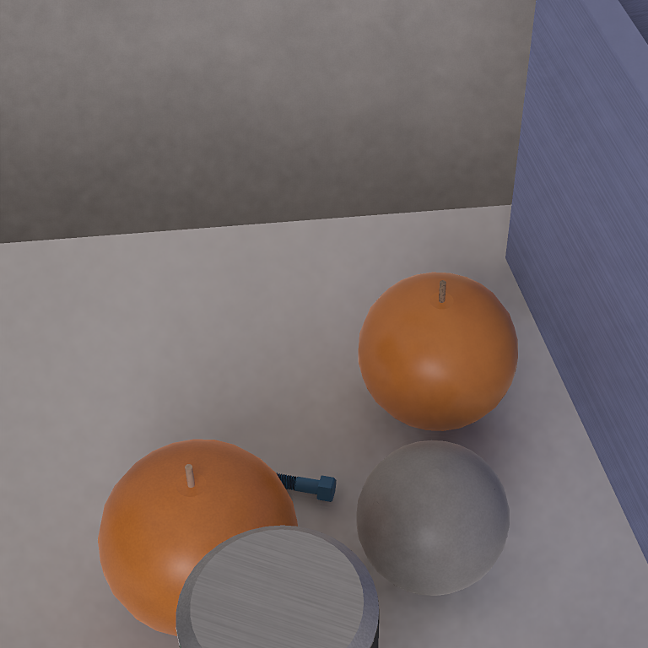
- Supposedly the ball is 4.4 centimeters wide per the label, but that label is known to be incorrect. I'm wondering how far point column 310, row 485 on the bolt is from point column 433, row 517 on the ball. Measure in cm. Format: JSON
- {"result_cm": 7.8}
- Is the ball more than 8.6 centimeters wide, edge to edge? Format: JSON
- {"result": false}
